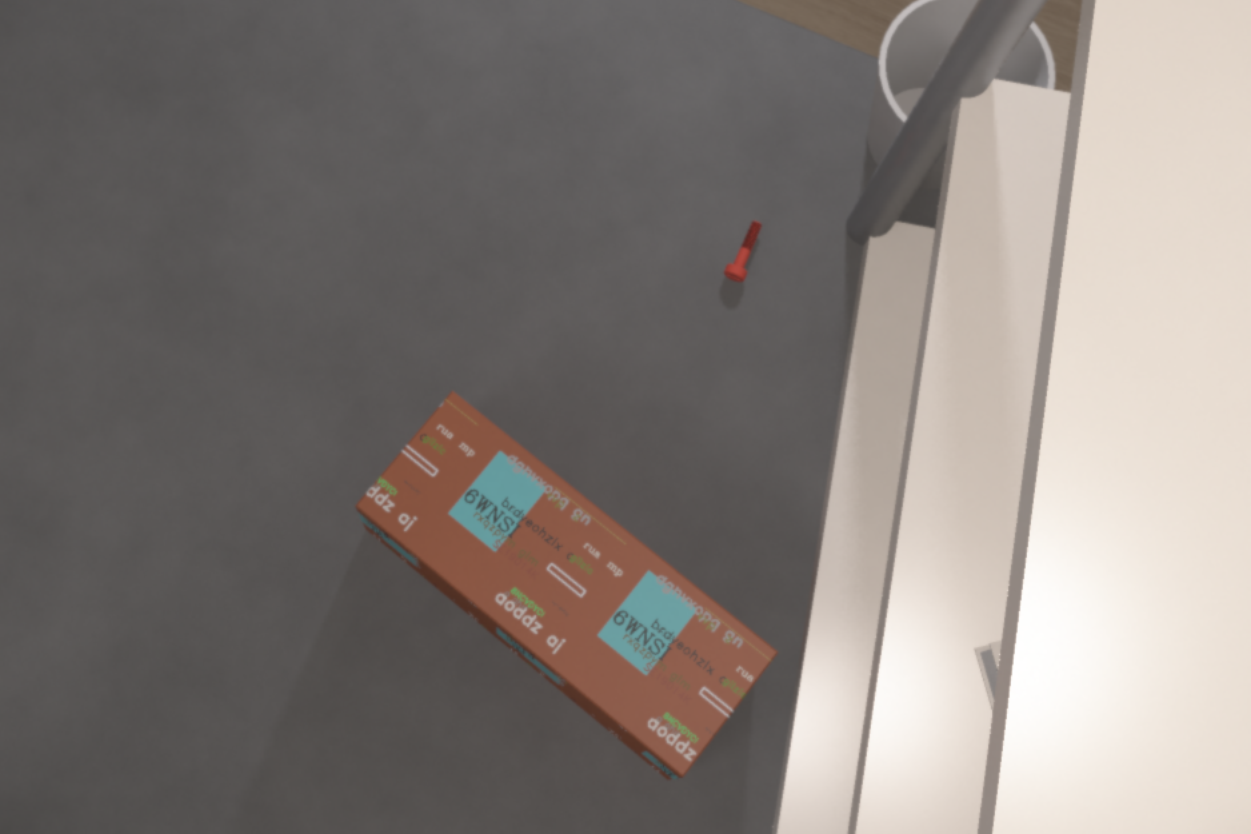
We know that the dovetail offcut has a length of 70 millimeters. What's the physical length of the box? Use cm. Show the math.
Depth ≈ 80.2 cm
Edges: (401, 449), (726, 718)
Size in the image = √((726 − 401)² + (718 − 449)²) = 422 px
Focal length ≈ 1780 px
True size = depth × size in the image / focal length = 80.2 × 422 / 1780 = 19.0 cm
